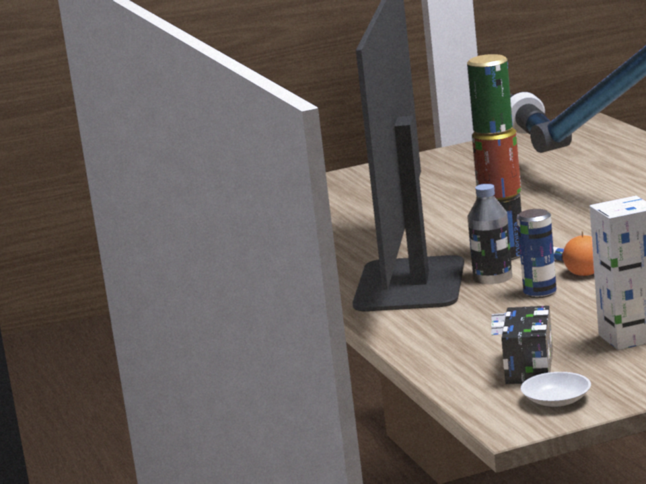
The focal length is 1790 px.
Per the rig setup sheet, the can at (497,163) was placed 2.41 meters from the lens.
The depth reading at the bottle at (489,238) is 2.36 meters.
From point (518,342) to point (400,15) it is 0.62 meters.
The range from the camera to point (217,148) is 2.04 meters.
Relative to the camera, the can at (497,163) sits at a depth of 2.41 meters.
